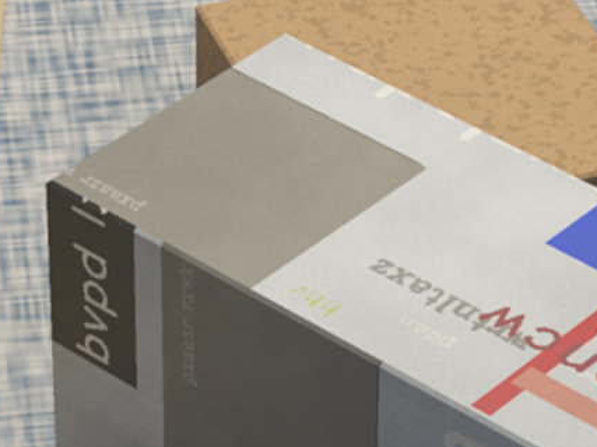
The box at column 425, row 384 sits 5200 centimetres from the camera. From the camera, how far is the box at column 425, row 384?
I think there's been a mix-up: it looks like 63.5 centimetres, not 5200 centimetres.
